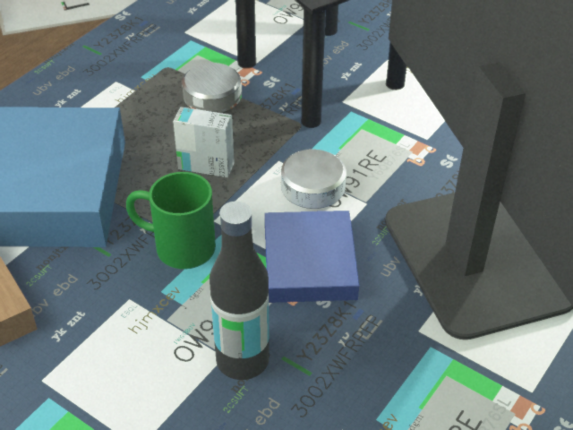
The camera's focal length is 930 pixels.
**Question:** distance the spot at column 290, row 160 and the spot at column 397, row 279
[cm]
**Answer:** 22 centimeters

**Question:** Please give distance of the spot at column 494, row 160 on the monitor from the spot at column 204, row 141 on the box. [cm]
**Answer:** 39.9 centimeters

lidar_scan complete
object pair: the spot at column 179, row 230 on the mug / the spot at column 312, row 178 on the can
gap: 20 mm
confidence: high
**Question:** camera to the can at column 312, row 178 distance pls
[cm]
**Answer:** 119.9 centimeters

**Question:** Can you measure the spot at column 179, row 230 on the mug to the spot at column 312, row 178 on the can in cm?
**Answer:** I think there's been a mix-up: it looks like 20.5 centimeters, not 20 mm.

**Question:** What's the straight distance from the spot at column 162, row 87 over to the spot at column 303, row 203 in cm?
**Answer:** 32.9 centimeters

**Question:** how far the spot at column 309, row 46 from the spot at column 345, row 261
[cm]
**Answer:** 30.3 centimeters

